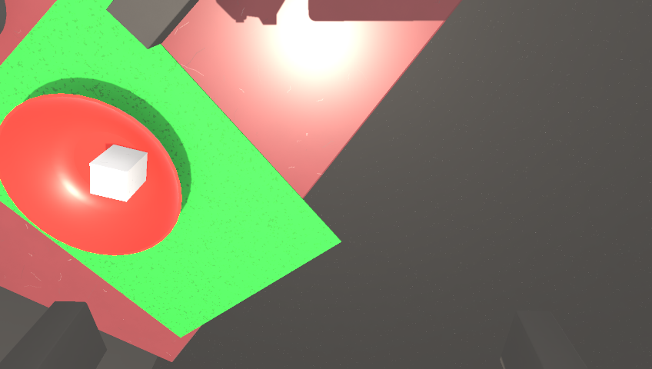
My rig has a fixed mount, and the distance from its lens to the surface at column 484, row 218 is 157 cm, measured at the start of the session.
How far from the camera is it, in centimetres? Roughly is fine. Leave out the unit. 157
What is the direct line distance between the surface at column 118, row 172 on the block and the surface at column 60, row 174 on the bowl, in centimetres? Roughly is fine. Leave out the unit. 11
